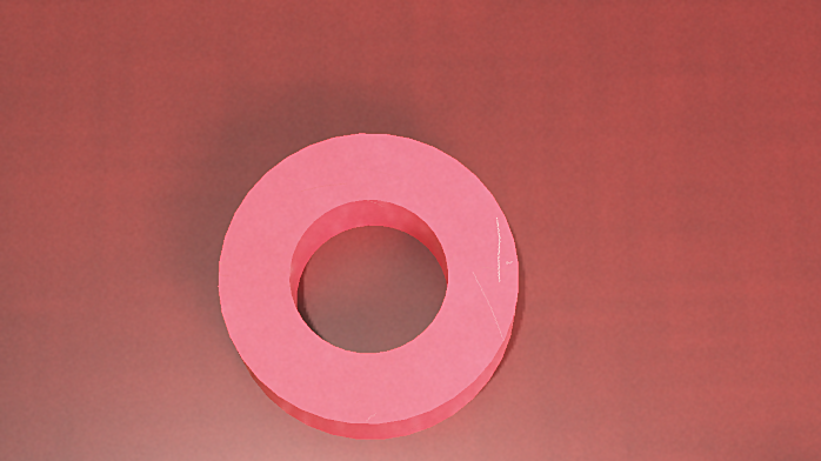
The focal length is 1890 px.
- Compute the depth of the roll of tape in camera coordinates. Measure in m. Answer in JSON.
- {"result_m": 0.385}
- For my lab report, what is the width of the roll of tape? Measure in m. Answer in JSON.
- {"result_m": 0.06}
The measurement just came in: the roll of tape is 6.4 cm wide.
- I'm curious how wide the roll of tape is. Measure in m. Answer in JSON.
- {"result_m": 0.064}
